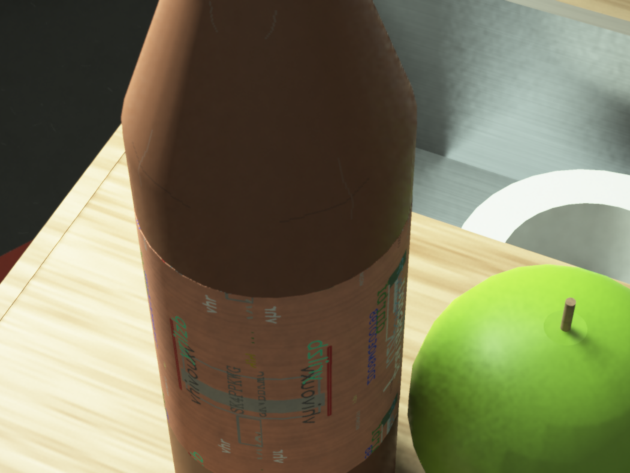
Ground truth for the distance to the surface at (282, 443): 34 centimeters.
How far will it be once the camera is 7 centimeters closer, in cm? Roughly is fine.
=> 27
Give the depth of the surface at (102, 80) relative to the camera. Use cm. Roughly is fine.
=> 255
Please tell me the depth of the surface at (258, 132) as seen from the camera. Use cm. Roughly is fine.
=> 27
